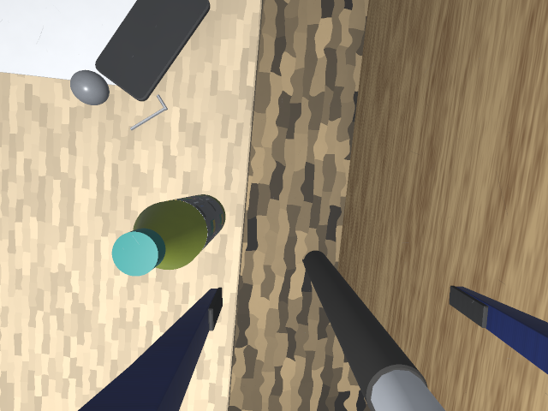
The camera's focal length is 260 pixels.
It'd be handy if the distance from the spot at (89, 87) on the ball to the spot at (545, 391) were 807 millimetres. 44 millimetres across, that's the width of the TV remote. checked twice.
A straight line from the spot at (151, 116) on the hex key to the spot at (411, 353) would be 596 millimetres long.
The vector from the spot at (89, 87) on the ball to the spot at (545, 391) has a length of 592 millimetres.
